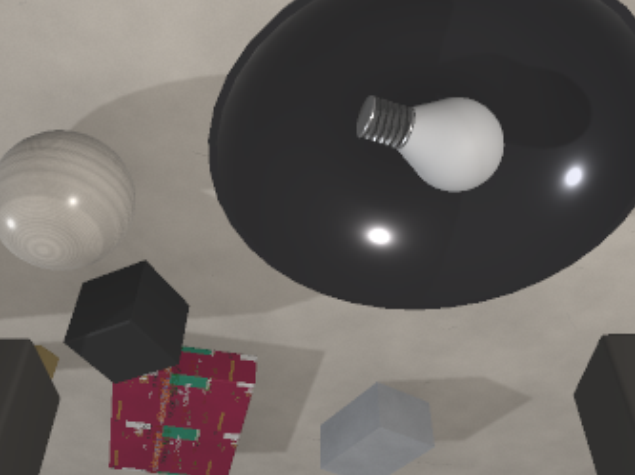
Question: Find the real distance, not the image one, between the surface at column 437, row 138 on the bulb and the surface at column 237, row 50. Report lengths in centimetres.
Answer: 8.4

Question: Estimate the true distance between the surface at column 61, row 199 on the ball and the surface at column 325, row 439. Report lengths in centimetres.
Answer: 26

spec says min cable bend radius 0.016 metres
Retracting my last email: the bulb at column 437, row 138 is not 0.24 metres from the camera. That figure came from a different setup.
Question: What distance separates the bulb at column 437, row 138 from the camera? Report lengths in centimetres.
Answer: 25.6

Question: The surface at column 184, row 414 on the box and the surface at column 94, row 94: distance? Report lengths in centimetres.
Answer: 21.2

